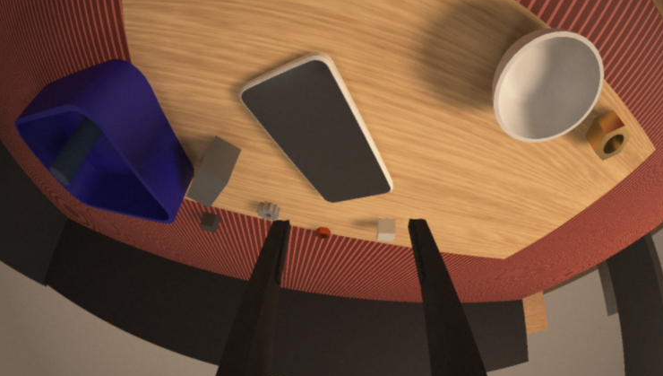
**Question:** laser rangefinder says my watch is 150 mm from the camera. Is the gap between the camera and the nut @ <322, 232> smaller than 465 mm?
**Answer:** yes

